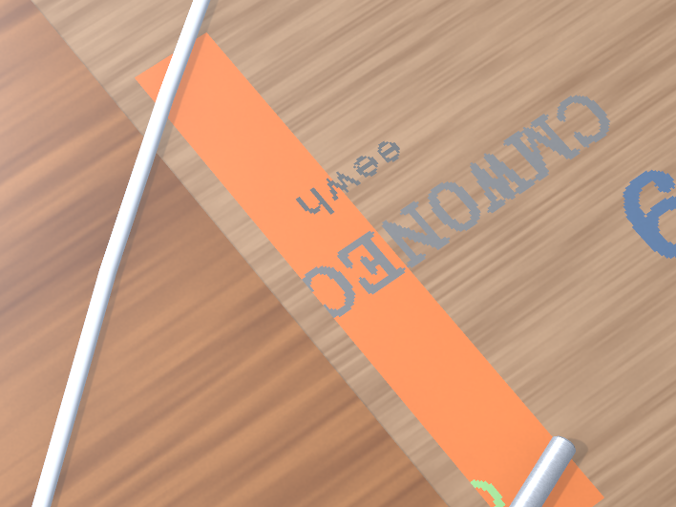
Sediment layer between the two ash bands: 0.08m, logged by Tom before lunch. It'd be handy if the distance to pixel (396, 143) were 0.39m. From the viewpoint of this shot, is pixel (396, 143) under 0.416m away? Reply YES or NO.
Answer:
NO.
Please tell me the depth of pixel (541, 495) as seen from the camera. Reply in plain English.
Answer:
Looks like 0.457m.
